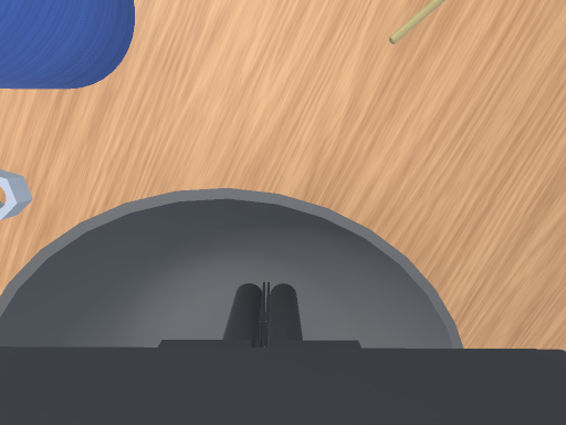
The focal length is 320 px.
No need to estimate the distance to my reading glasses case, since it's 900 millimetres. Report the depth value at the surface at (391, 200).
Looks like 133 millimetres.
